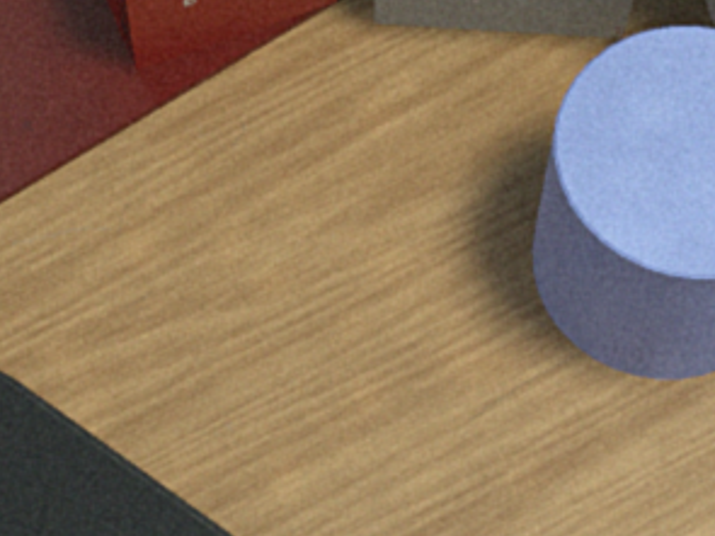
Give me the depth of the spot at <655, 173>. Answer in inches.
Roughly 17.2 inches
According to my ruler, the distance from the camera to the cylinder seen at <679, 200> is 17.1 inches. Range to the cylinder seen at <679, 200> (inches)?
17.1 inches
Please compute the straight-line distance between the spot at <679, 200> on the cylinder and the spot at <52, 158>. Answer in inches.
Roughly 5.5 inches
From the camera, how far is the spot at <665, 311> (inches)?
Roughly 17.5 inches
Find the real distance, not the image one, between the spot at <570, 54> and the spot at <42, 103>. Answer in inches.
Roughly 4.6 inches
